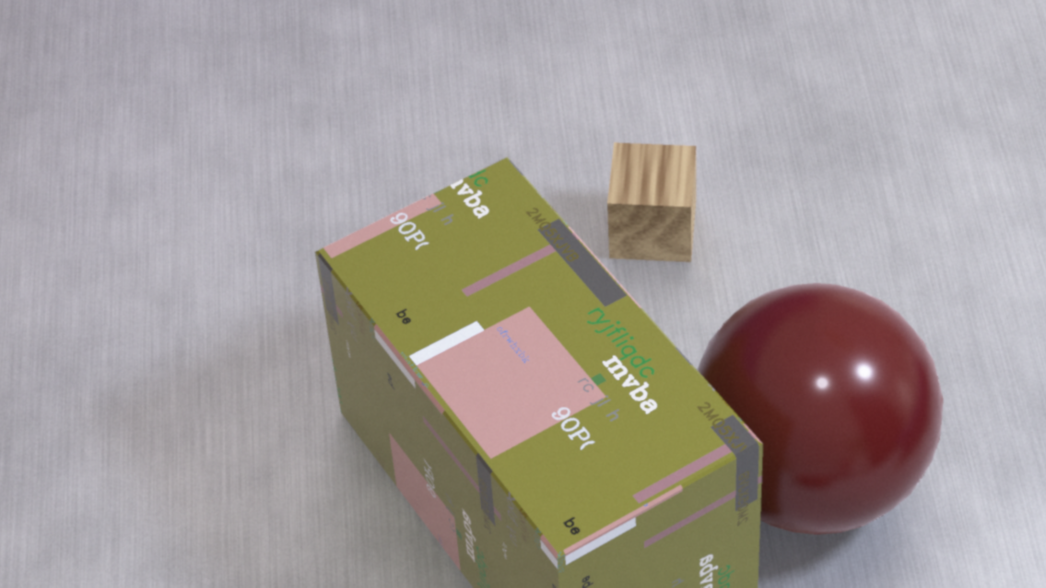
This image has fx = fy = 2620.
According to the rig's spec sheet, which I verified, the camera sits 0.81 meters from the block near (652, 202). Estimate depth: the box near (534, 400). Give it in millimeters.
697
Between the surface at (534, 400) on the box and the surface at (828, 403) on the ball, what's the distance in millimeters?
80
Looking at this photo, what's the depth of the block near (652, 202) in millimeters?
810
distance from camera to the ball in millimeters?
707
